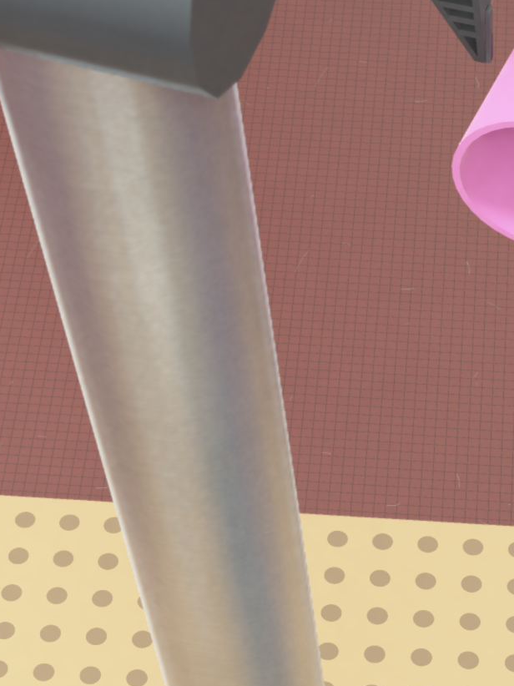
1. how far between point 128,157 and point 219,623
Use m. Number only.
0.183
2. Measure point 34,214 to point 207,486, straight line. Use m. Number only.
0.087
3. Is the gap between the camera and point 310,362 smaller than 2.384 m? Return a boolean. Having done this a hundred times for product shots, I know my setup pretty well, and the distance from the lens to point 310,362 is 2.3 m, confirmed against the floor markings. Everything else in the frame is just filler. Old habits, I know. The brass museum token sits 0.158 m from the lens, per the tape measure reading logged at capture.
true
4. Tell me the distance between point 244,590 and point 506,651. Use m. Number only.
0.657
